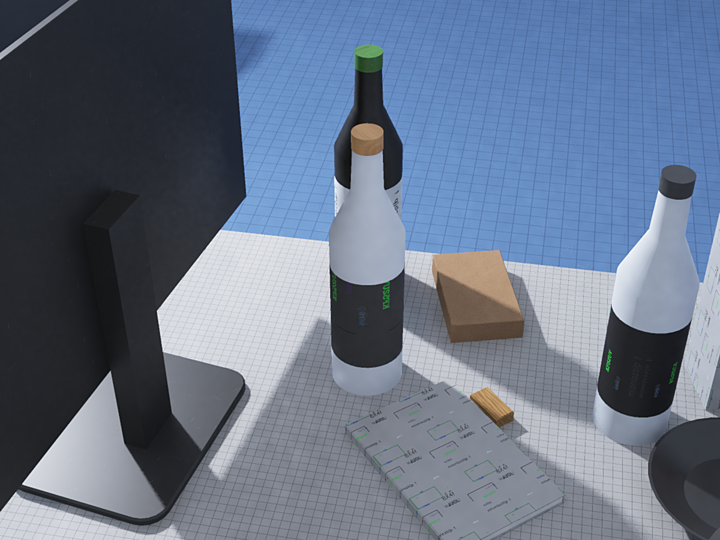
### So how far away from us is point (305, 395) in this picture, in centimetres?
120.2

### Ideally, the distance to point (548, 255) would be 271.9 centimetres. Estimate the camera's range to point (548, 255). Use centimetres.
266

